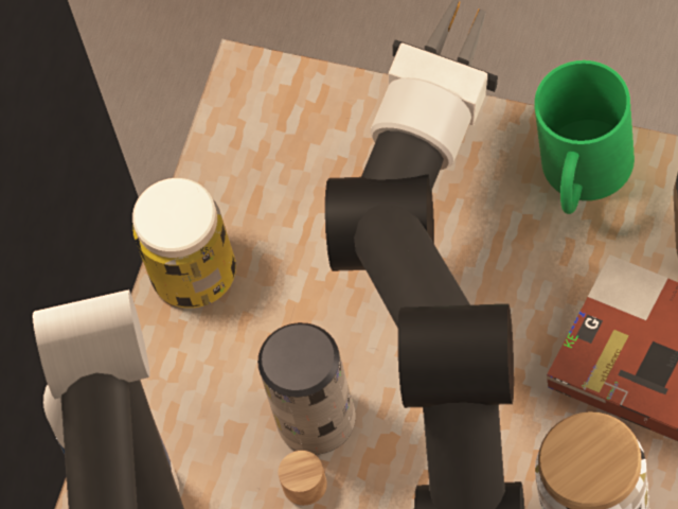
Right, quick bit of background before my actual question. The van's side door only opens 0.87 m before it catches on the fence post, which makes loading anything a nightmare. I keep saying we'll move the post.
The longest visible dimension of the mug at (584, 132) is 0.12 m.
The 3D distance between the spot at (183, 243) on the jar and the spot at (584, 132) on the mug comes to 0.37 m.
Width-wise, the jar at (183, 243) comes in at 0.07 m.
